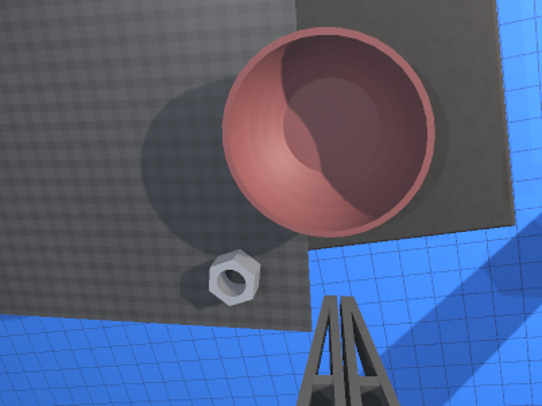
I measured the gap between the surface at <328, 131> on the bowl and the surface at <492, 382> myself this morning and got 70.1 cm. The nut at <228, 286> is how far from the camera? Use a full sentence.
The distance between the lens and the nut at <228, 286> is 19.5 cm.
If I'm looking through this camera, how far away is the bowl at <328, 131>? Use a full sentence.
Measured from the camera, the bowl at <328, 131> is 16.4 cm away.
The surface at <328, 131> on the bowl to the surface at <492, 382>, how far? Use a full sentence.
From the surface at <328, 131> on the bowl to the surface at <492, 382> it is 70.1 cm.
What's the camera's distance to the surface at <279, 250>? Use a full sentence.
The surface at <279, 250> has a depth from the camera of 18.9 cm.
